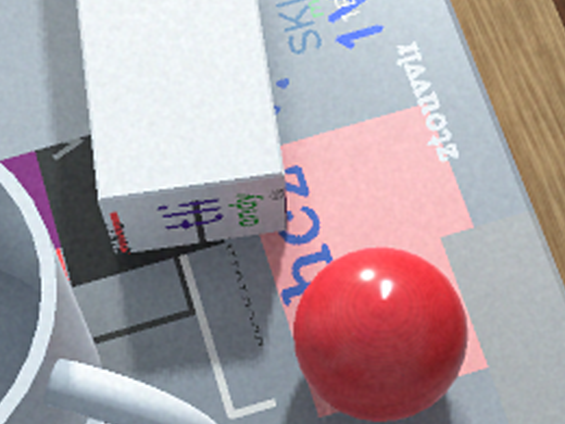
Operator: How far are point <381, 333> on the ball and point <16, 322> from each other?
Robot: About 0.095m.
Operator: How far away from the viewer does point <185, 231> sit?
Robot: About 0.393m.
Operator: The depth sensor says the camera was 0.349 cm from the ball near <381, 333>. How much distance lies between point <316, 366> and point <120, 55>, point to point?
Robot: About 0.089m.
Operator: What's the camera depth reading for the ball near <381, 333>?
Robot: It looks closer to 0.349m, so I'd double-check that 0.349 cm.
